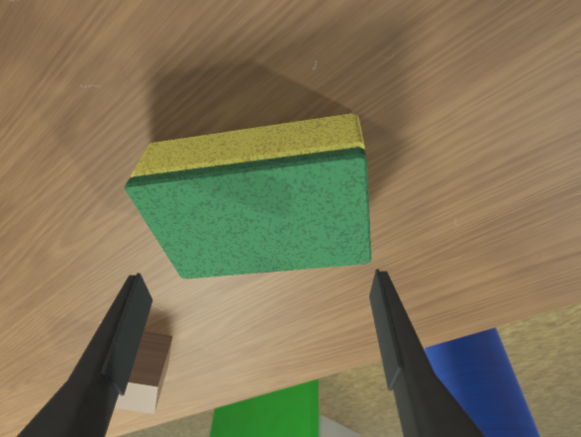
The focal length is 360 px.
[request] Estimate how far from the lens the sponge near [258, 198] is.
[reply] Approximately 132 millimetres.
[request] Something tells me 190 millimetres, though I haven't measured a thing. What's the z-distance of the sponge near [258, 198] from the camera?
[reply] Approximately 132 millimetres.
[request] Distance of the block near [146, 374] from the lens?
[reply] Approximately 244 millimetres.
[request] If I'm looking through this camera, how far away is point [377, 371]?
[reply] Approximately 2089 millimetres.
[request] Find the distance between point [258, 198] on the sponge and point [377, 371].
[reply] Approximately 2209 millimetres.
